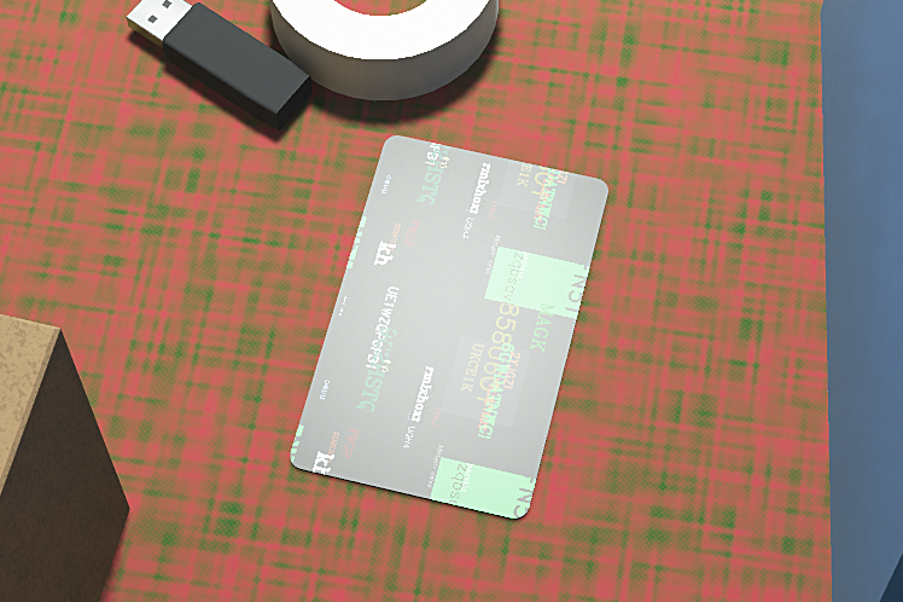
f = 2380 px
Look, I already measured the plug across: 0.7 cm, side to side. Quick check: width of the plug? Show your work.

Actual size = 0.7 cm (given)
There's nothing to calculate: the width is 0.7 cm.
